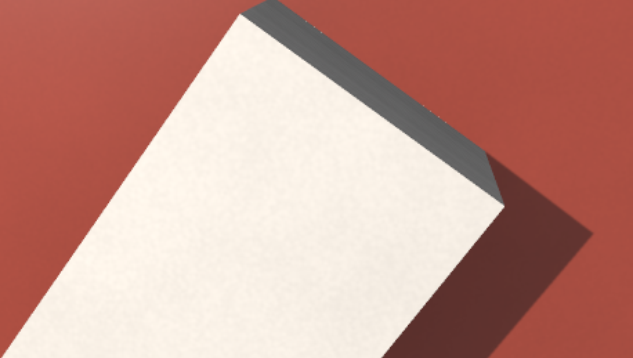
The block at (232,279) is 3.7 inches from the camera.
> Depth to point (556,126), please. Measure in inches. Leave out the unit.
4.4
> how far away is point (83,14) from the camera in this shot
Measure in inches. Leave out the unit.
4.4
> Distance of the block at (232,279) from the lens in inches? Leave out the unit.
3.7
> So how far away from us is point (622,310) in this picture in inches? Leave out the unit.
4.6
